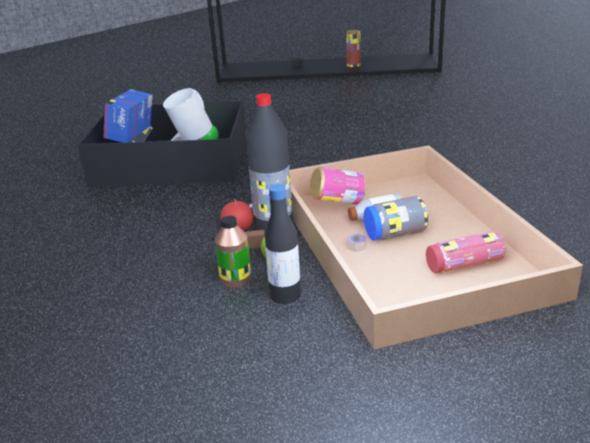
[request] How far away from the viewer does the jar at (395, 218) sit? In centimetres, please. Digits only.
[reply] 136.6
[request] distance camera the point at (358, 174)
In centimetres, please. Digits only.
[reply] 146.8
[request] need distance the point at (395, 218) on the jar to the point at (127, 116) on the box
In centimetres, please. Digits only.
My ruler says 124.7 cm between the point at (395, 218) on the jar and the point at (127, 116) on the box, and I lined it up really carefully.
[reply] 124.7
